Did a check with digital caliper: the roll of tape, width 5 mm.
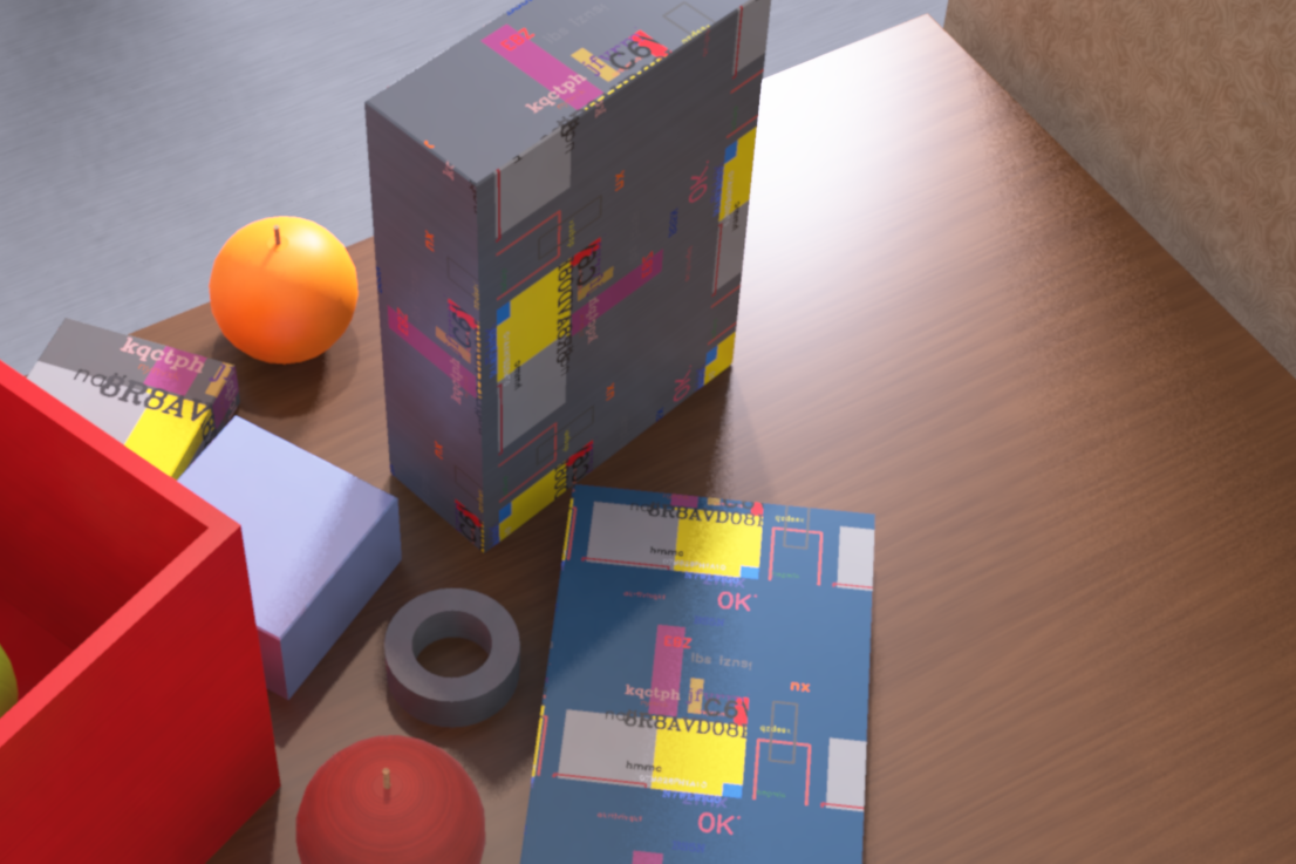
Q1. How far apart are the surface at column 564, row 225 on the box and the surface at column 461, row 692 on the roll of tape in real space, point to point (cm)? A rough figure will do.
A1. 19 cm or so.

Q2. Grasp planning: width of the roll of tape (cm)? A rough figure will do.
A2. About 5 cm, going by the photo. Is 5 mm a typo?

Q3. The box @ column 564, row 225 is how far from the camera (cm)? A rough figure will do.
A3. Around 88 cm.

